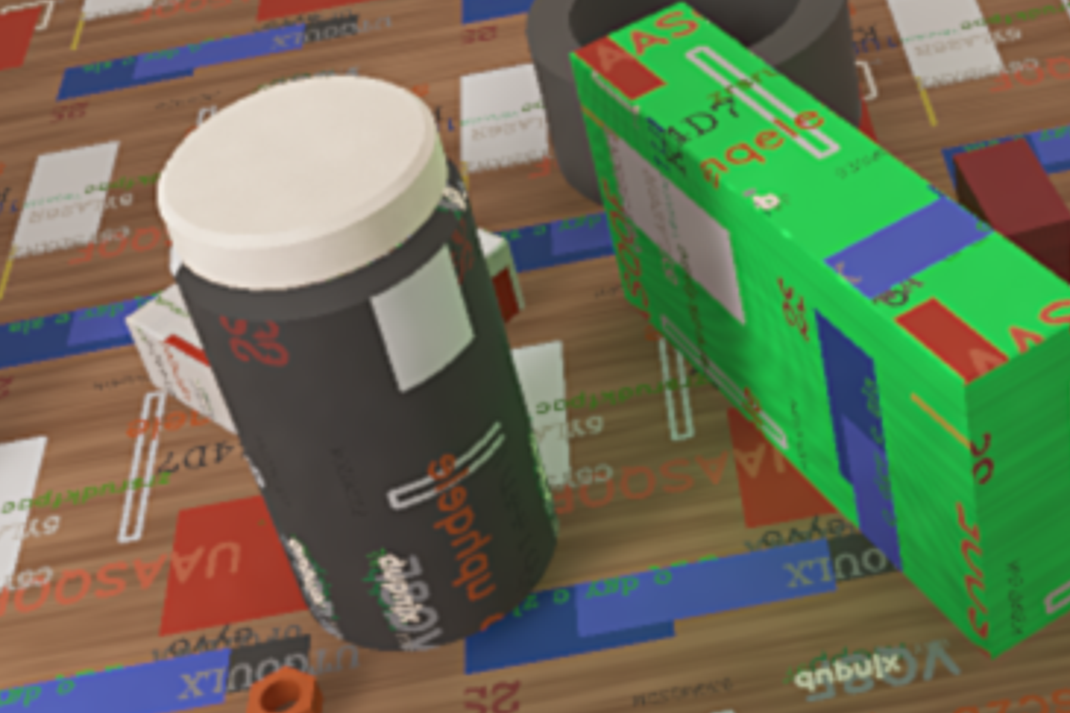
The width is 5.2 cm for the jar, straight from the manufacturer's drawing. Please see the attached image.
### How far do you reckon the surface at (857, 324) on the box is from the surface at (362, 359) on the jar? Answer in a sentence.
I get 8.8 cm.

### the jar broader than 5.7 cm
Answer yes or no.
No

